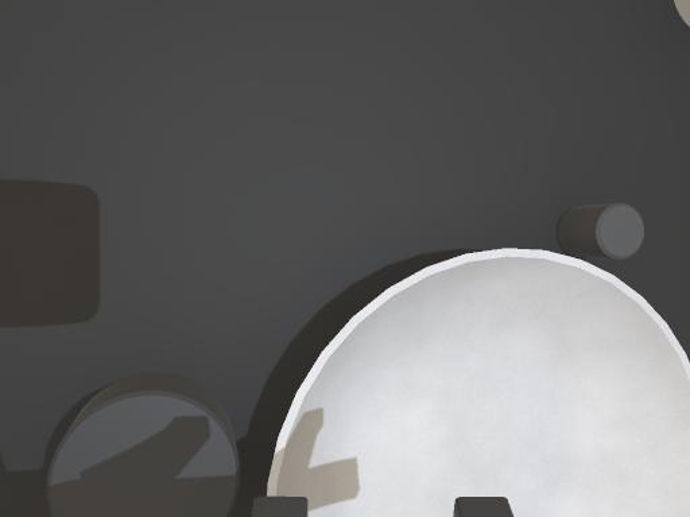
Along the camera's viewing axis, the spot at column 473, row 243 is 24.4 cm out.
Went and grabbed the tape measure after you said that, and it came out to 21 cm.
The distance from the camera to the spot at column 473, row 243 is 21 cm.
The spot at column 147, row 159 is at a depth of 18.2 cm.
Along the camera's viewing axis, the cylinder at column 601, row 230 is 19.6 cm out.
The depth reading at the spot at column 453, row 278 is 18.3 cm.
